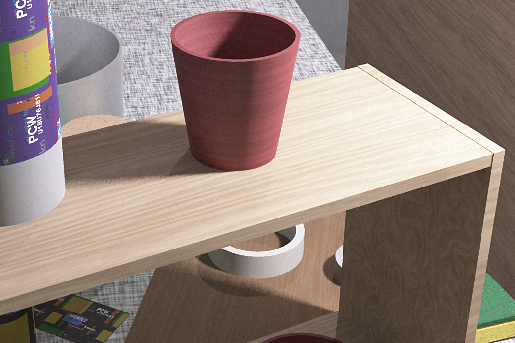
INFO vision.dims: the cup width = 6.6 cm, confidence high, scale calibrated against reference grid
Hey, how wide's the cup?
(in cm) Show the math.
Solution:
Actual size = 6.6 cm (as stated)
There's nothing to calculate: the width is 6.6 cm.
